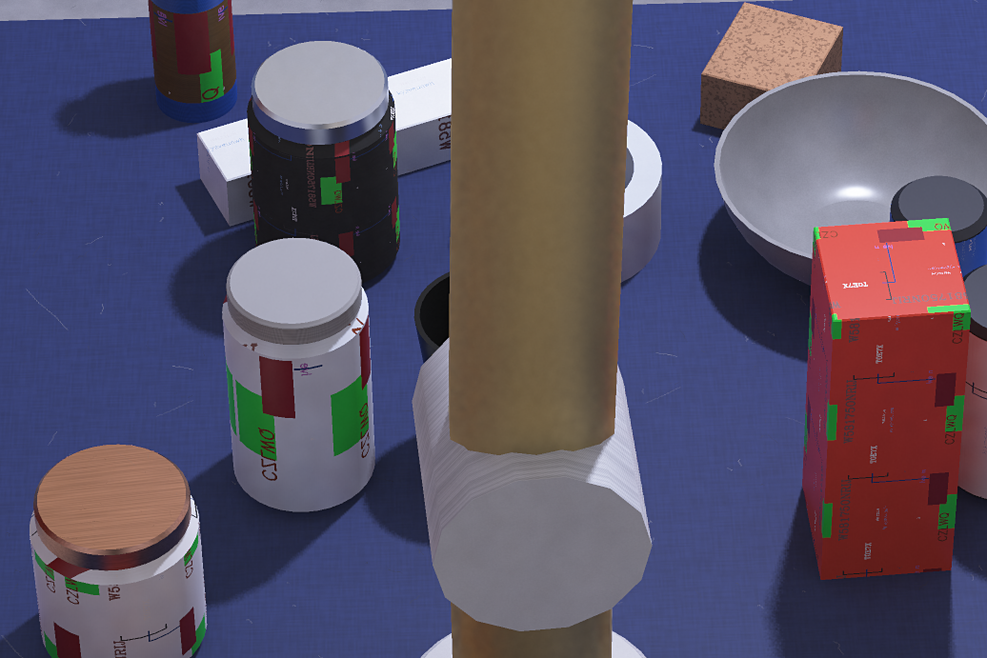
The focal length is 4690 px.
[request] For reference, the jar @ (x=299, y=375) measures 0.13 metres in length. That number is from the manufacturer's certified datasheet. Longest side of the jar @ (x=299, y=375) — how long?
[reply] 0.13 metres
